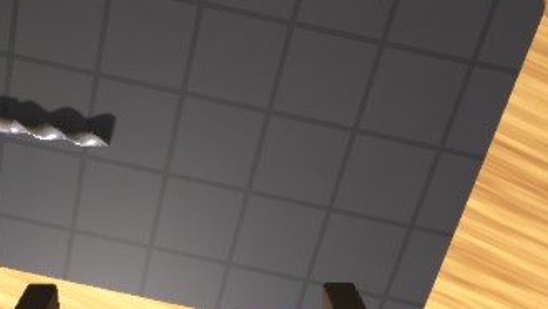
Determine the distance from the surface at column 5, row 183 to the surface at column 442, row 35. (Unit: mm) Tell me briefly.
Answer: Close to 276 mm.
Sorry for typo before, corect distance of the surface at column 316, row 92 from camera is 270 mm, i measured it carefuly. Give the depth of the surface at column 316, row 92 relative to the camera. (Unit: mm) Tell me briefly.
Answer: I'll go with the given 270 mm.
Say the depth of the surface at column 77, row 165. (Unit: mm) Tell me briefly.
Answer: The camera is 264 mm from the surface at column 77, row 165.
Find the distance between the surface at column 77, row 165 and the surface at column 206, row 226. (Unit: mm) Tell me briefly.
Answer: Straight line: 91 mm.
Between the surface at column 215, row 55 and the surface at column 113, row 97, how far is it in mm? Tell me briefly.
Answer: I get 65 mm.
